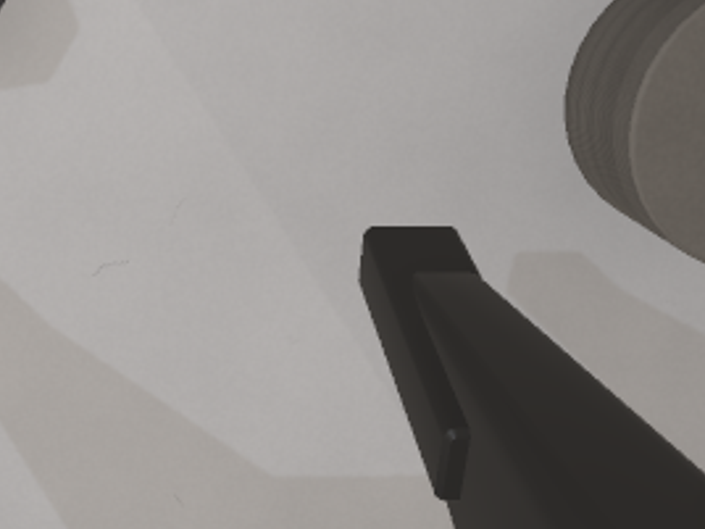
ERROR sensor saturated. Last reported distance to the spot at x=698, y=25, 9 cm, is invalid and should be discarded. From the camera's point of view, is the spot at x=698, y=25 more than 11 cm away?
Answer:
yes
